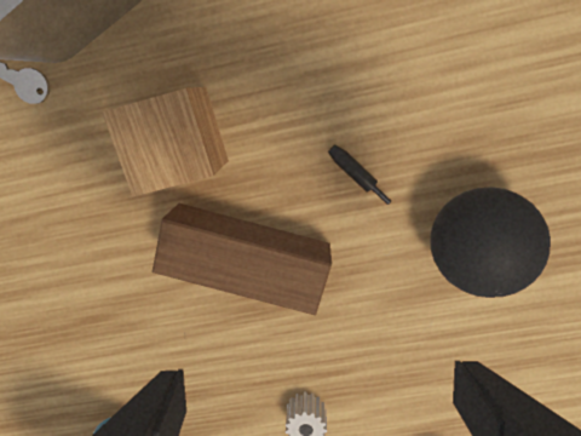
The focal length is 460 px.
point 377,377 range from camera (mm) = 299
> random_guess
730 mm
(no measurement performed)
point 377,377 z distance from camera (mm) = 299
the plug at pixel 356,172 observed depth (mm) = 253
